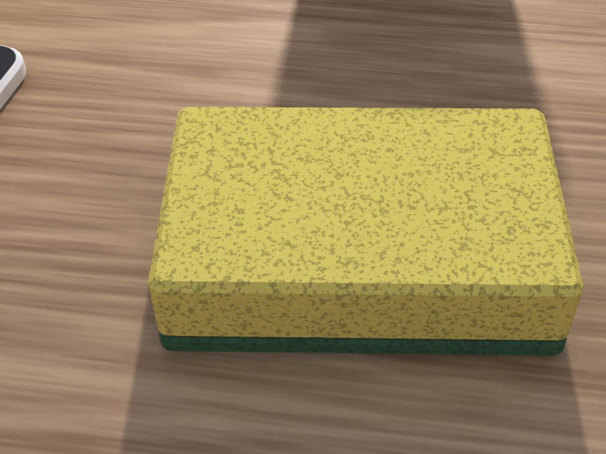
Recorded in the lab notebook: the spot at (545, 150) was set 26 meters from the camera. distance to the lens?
About 0.265 meters, going by the photo. Is 26 meters a typo?
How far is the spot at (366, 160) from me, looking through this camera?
0.263 meters
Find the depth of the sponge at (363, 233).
0.244 meters
